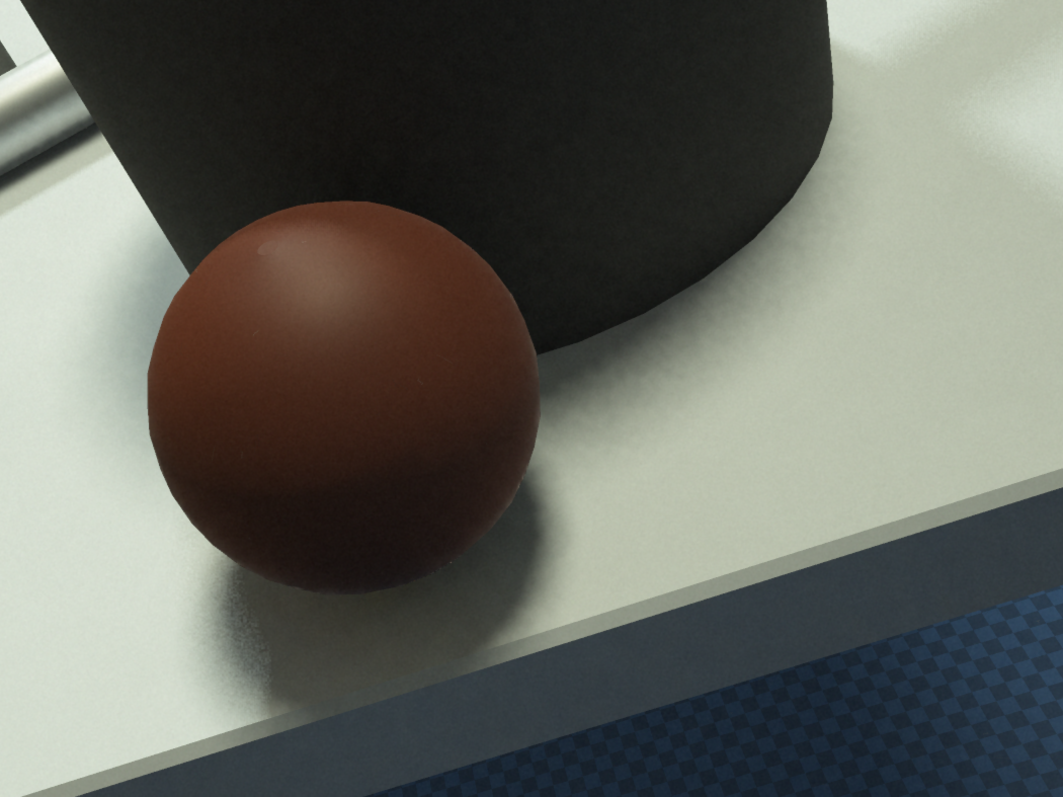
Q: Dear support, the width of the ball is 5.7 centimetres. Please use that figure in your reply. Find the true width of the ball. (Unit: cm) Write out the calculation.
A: Real span ≈ 5.7 cm (given)
Answer: 5.7 cm
